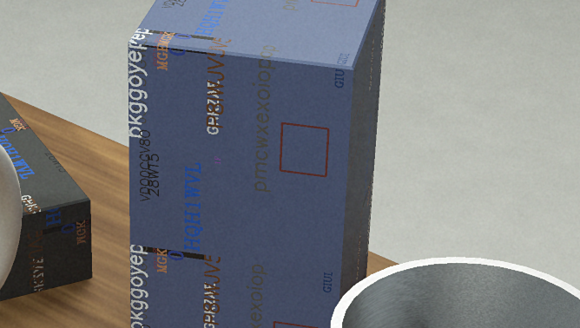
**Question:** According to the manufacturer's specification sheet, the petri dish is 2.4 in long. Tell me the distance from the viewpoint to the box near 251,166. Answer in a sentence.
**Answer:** Measured from the camera, the box near 251,166 is 22 in away.

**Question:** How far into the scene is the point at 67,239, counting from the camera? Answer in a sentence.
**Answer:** Along the camera's viewing axis, the point at 67,239 is 25 in out.

